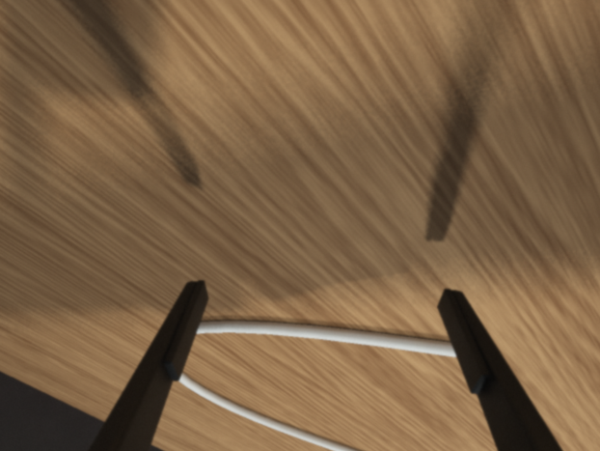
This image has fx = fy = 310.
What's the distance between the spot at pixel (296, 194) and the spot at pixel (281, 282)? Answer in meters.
0.055
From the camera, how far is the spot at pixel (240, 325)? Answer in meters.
0.185
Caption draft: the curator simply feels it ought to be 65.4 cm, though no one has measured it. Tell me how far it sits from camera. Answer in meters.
0.185
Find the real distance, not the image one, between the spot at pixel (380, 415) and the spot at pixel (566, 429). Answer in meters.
0.113
